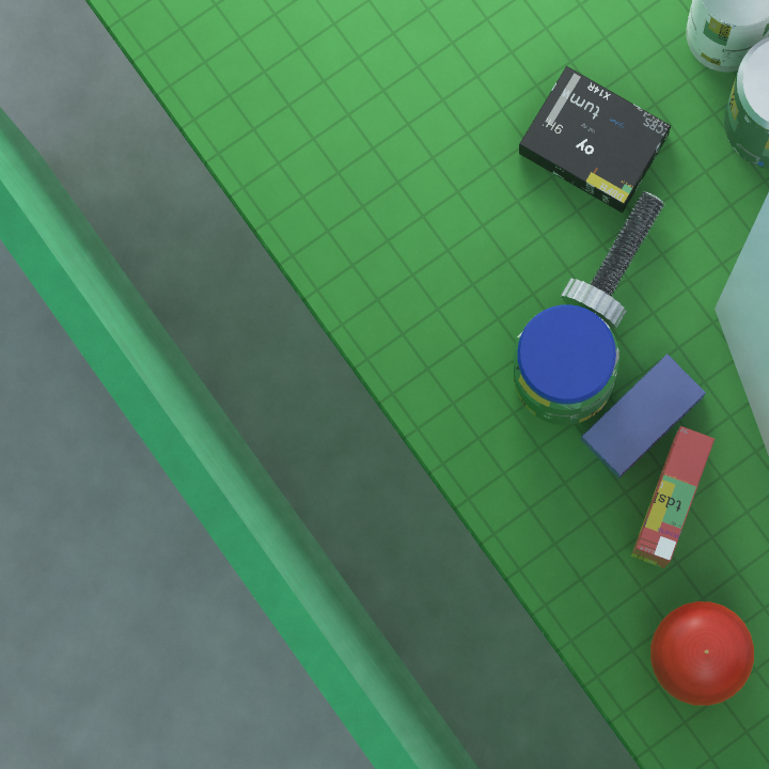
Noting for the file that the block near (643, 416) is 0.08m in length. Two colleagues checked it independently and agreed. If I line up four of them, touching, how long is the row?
0.32m
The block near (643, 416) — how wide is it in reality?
0.04m
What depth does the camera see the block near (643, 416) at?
1.48m
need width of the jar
0.06m
